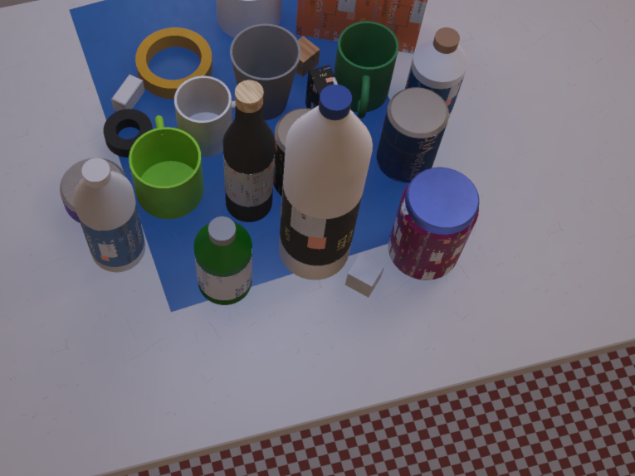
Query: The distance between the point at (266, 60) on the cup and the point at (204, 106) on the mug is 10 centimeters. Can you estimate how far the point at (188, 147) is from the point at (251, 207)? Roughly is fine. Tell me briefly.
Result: 11 centimeters
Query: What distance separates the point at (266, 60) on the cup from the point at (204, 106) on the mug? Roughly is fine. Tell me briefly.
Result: I get 10 centimeters.
